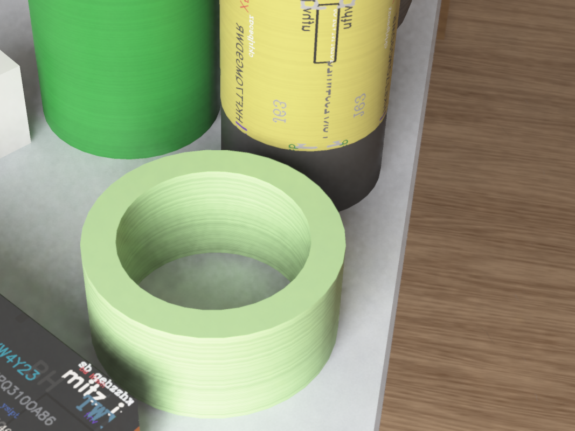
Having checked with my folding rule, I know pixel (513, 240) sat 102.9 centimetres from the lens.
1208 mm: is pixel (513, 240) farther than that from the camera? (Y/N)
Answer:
N
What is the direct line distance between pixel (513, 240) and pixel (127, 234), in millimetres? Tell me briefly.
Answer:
A straight line from pixel (513, 240) to pixel (127, 234) would be 707 mm long.
